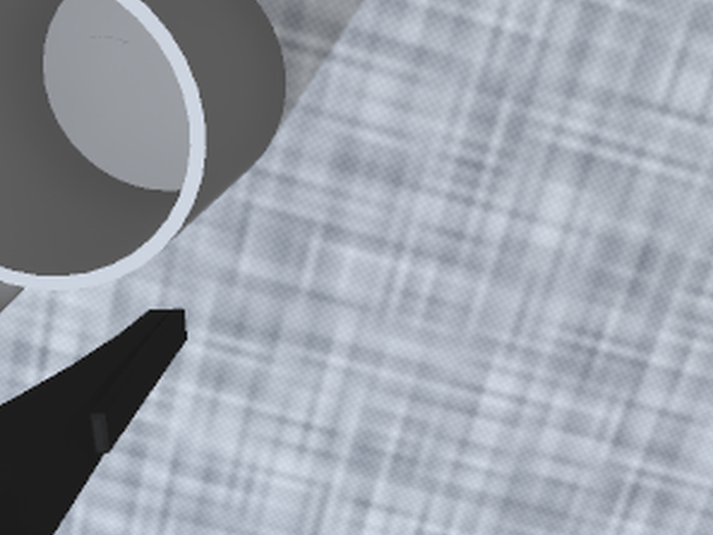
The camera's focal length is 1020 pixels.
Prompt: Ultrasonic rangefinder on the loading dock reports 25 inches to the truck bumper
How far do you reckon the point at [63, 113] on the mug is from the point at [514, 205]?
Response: Just about 4.8 inches.

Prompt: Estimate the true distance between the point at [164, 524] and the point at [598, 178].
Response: Looks like 6.7 inches.

